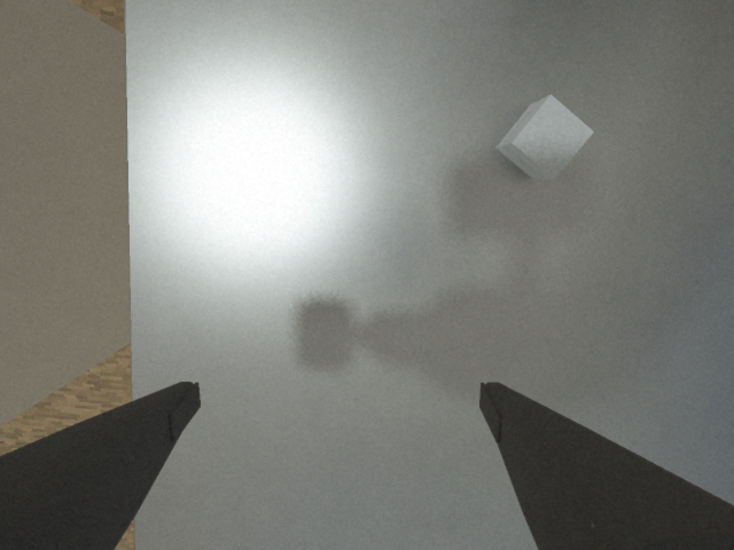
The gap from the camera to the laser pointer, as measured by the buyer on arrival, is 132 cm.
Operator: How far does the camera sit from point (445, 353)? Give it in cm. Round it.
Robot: roughly 25 cm
